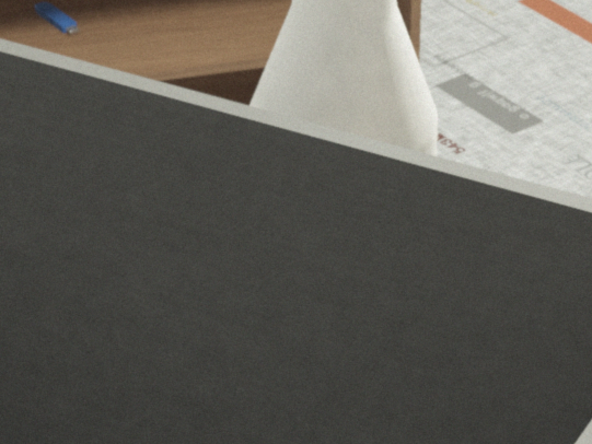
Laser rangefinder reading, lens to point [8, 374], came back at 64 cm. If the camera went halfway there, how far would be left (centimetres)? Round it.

32 cm

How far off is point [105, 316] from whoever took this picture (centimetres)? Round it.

61 cm

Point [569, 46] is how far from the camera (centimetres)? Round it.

215 cm

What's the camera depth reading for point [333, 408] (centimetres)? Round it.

59 cm

